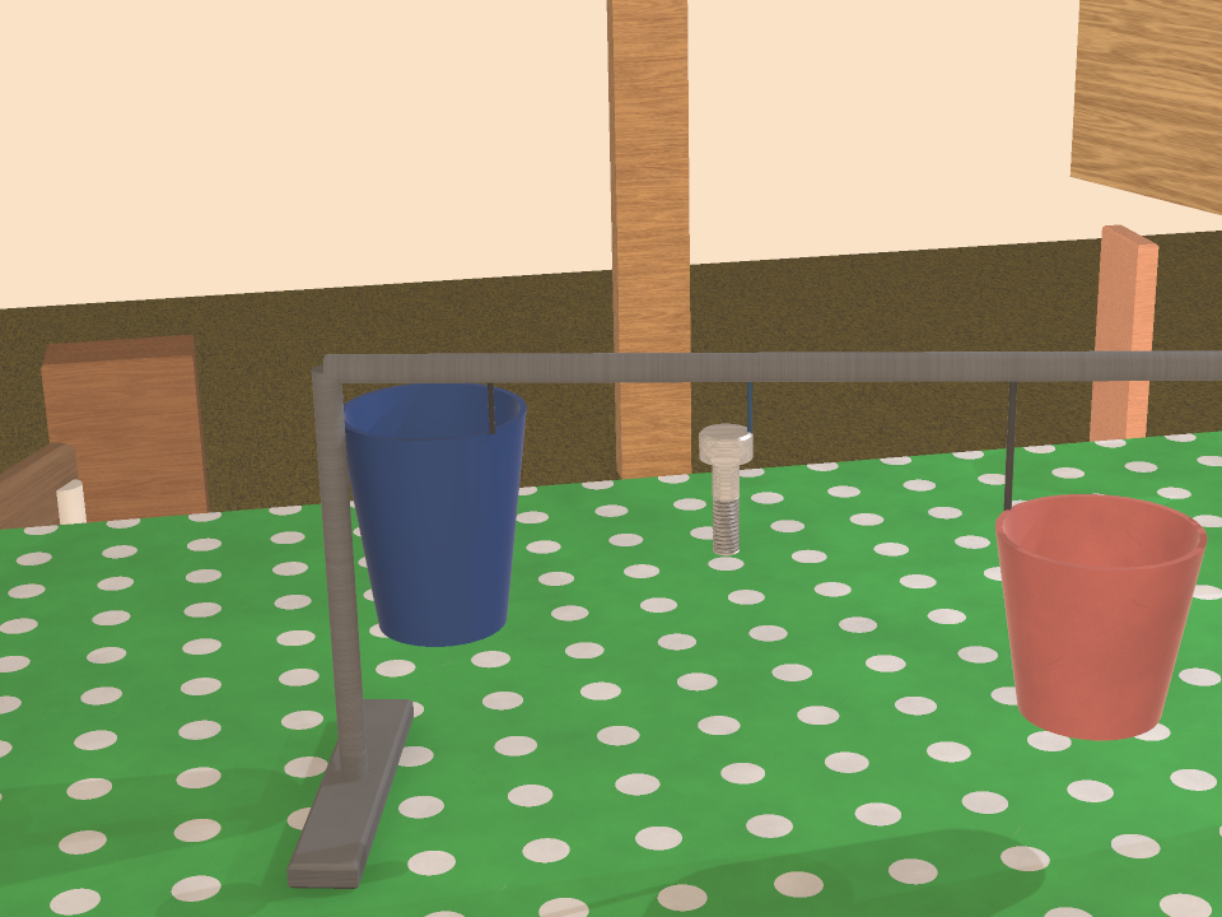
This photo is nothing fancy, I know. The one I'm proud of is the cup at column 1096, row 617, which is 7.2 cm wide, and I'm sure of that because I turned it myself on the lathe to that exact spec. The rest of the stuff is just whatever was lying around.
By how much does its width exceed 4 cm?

3.2 cm.

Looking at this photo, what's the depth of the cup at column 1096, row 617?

82.8 cm.

